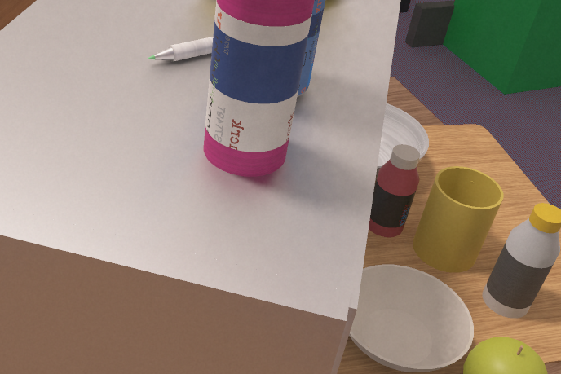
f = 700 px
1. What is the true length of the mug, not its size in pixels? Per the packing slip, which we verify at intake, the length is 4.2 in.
It's 4.2 in.
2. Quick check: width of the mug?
2.5 in wide.
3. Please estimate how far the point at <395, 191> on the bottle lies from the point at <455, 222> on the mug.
2.6 in
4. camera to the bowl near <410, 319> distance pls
25.3 in from the camera.
